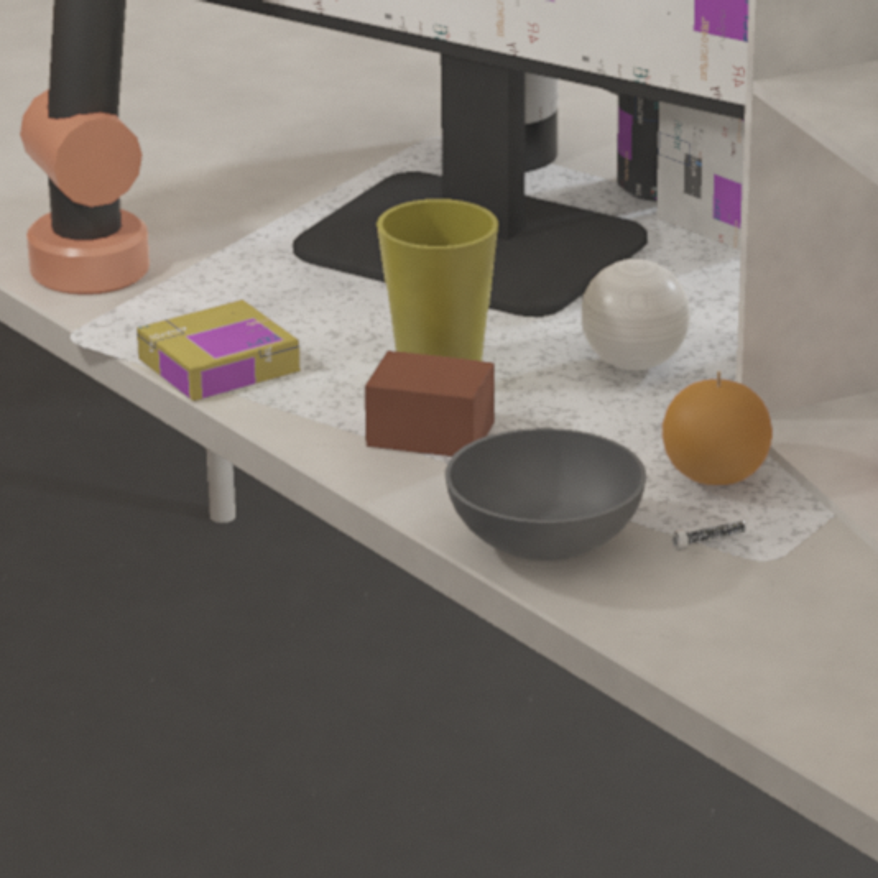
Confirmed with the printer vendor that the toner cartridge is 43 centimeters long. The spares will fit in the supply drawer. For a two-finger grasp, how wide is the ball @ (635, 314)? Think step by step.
Distance: about 230.6 cm
Endpoints: (581, 314), (689, 314)
Apparent span = 689 - 581 = 108 px
Focal length: about 3460 px
True span = distance * apparent span / focal length = 230.6 * 108 / 3460 = 7.2 cm
